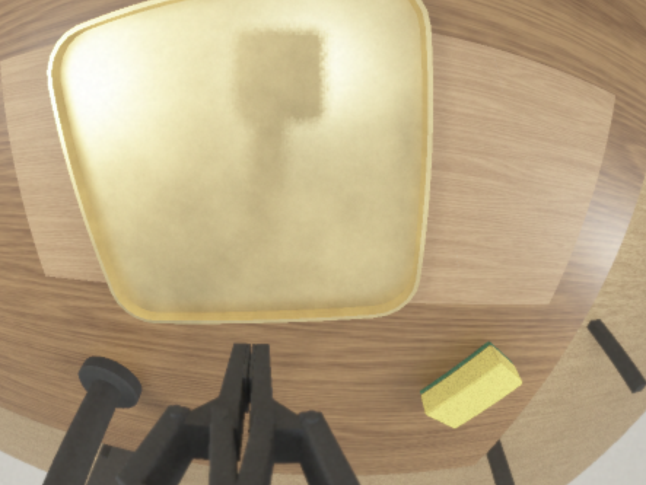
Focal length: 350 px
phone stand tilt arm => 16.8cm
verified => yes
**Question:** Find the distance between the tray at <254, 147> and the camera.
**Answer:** 24.6cm

